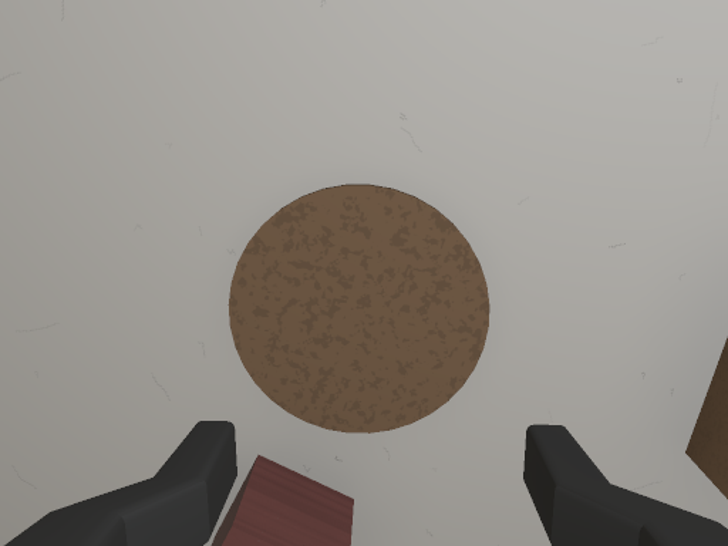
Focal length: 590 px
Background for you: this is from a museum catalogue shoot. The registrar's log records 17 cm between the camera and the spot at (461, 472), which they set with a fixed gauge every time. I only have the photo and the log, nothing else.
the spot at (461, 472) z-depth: 17 cm
